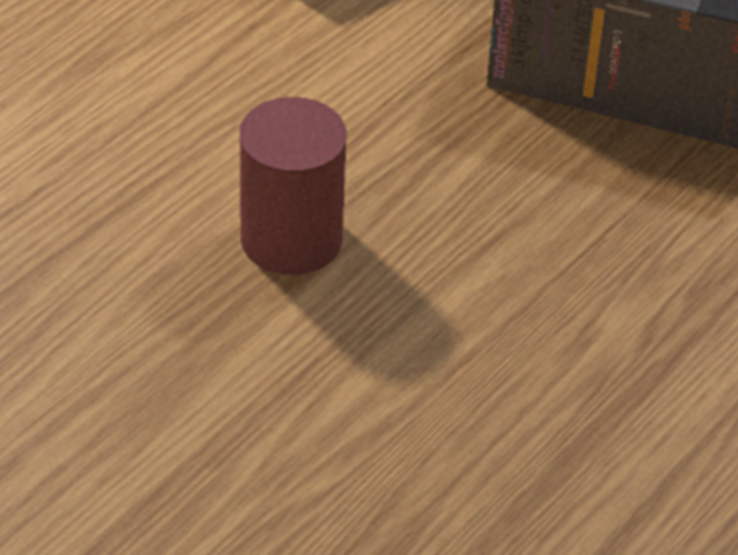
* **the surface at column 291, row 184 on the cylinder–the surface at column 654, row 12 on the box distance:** 178mm.
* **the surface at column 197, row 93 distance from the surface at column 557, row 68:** 158mm.
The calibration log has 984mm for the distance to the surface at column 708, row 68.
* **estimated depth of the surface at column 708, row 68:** 984mm.
